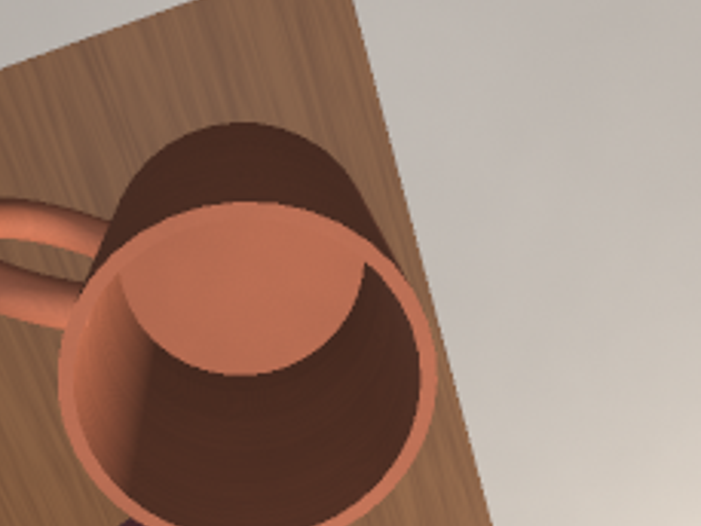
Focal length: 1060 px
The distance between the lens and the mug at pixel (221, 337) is 11 inches.
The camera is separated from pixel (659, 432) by 12 inches.
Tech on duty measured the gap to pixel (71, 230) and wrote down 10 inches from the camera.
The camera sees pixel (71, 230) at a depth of 10 inches.
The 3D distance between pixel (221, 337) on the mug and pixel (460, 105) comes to 3 inches.
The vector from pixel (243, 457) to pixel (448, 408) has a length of 3 inches.
